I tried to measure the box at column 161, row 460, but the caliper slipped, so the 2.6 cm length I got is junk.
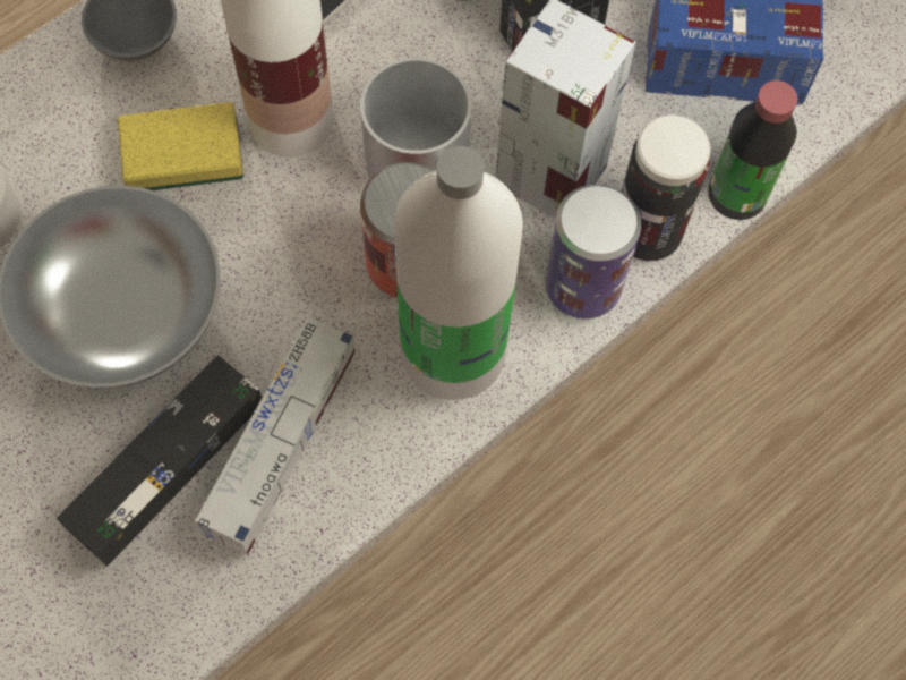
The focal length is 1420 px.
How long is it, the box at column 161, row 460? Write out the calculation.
Depth ≈ 111.1 cm
Edges: (81, 542), (244, 376)
Apparent size = sqrt((244 - 81)^2 + (542 - 376)^2) = 233 px
True size = depth * apparent size / focal length = 111.1 * 233 / 1420 = 18.2 cm
